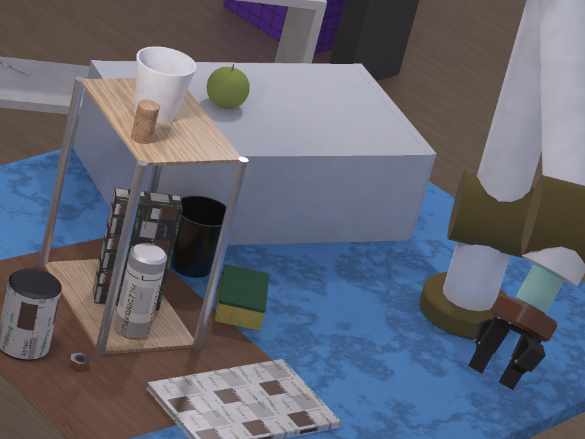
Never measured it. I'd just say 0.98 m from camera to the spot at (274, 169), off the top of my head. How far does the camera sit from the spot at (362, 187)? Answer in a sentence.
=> In camera coordinates, the spot at (362, 187) has a depth of 3.74 m.
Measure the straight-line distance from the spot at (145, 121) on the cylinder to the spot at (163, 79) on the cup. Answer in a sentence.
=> Taking depth into account, the spot at (145, 121) on the cylinder and the spot at (163, 79) on the cup are 0.07 m apart.
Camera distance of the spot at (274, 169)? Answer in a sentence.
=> The scene depth at the spot at (274, 169) is 3.65 m.
